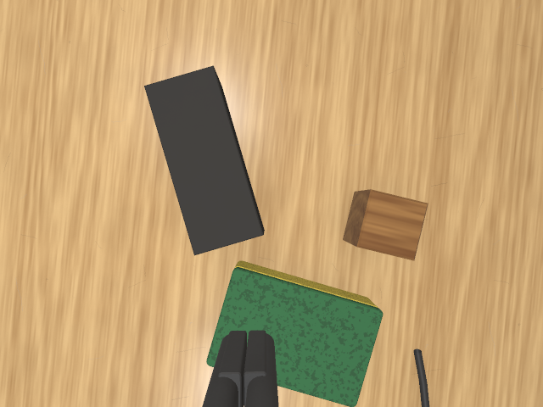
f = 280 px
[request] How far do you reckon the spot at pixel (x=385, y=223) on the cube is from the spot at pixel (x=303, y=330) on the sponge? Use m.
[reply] Roughly 0.097 m in a straight line.
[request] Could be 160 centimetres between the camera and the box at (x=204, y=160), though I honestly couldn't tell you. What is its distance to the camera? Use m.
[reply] Depth: 0.199 m.
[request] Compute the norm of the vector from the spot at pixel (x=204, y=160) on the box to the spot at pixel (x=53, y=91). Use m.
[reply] Straight line: 0.154 m.
